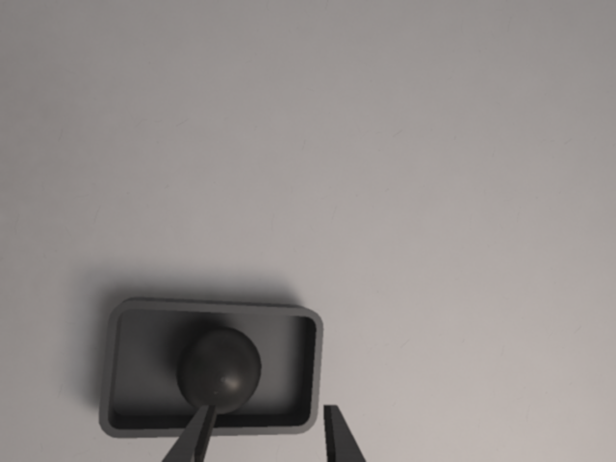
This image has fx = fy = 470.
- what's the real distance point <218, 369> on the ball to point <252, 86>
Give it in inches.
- It's about 9.8 in.
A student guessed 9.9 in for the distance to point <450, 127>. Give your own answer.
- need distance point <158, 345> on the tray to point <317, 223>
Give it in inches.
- About 6.9 in.
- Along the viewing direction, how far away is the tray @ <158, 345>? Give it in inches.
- The tray @ <158, 345> sits about 15.5 in away.
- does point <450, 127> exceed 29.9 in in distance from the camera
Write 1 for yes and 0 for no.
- 0
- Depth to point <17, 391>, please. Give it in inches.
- It's about 14.4 in away.
